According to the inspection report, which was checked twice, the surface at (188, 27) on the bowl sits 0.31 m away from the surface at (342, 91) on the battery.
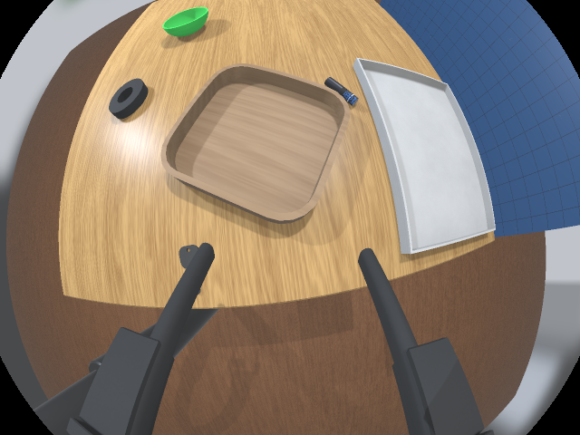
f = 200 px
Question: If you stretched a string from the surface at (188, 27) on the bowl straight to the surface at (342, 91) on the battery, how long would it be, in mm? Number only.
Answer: 310

